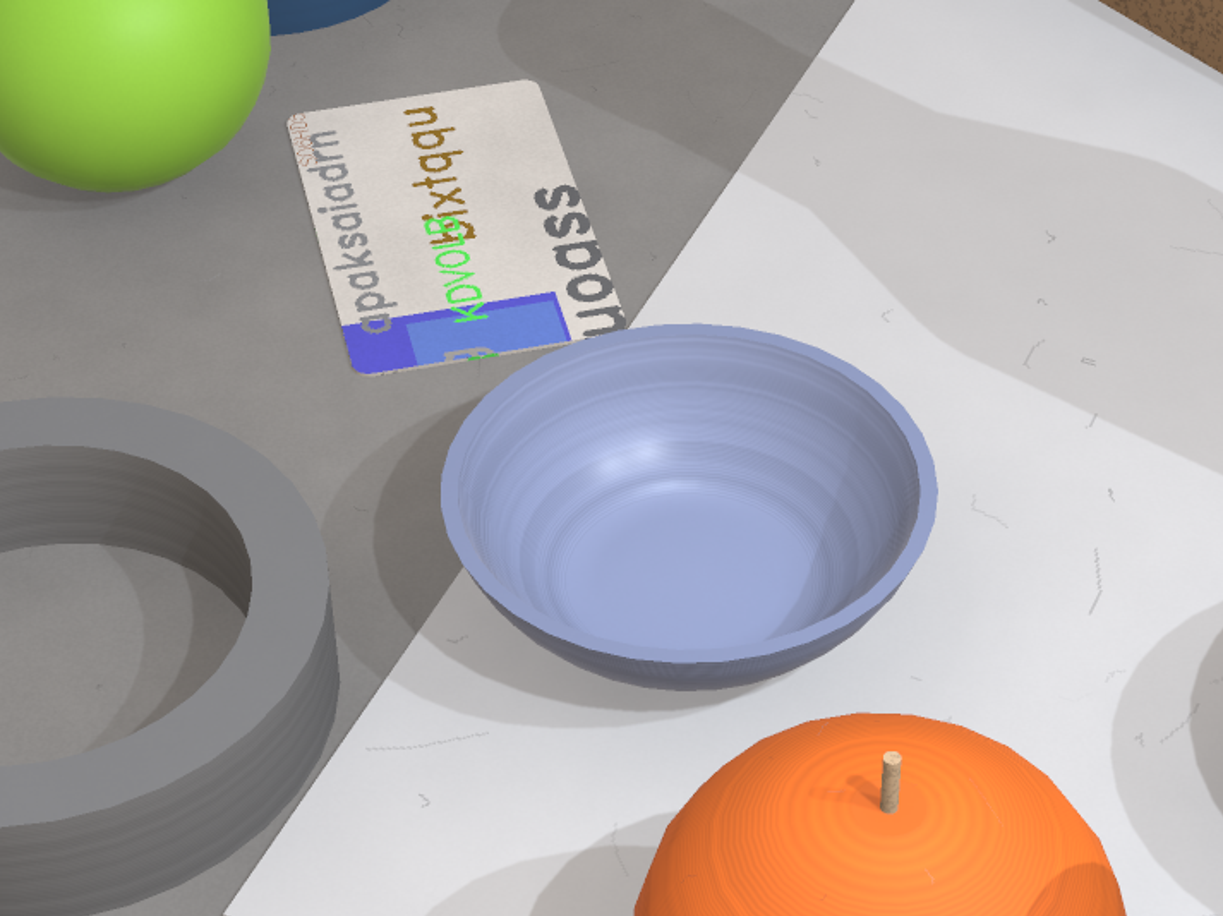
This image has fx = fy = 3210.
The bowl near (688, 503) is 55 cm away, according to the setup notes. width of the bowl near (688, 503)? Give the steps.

Depth ≈ 55.0 cm (as stated)
Opposite edges: (441, 507), (935, 507)
Size in pixels = 935 − 441 = 494 px
Actual size = depth × size in pixels / focal length = 55.0 × 494 / 3210 = 8.5 cm
